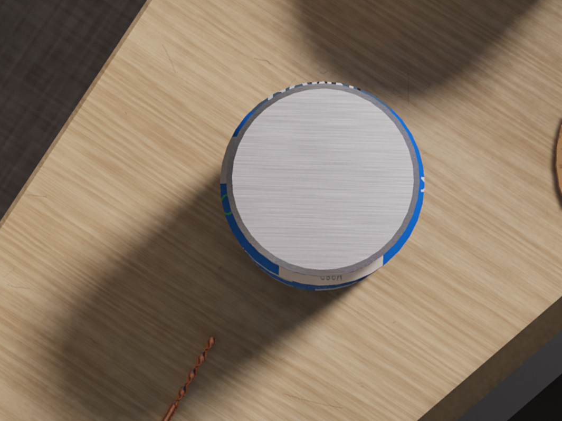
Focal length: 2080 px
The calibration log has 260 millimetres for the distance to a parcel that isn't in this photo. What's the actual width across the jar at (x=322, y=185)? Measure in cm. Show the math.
Depth ≈ 68.4 cm
Edges: (237, 240), (407, 127)
Size in pixels = √((407 − 237)² + (240 − 127)²) = 204 px
Real size = depth × size in pixels / focal length = 68.4 × 204 / 2080 = 6.7 cm
